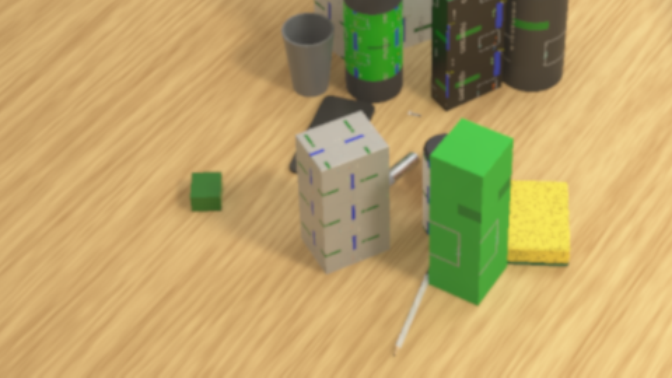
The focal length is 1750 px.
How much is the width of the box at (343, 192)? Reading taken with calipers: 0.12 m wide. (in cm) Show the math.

Real span = 12.0 cm (from the question)
No estimate is needed, so the answer is 12.0 cm.
